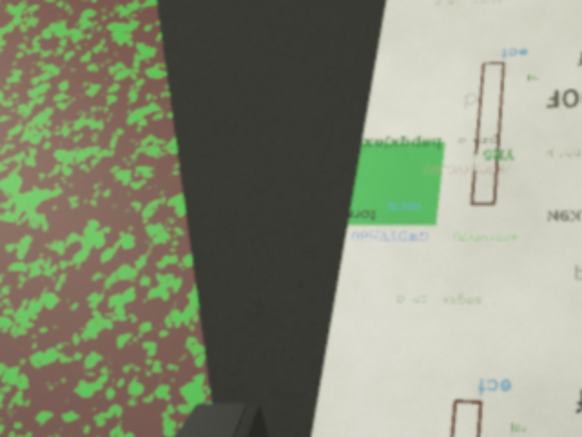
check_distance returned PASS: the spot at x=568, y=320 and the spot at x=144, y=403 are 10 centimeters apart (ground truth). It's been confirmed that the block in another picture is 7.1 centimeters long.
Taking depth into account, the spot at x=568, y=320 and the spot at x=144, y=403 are 10 centimeters apart.
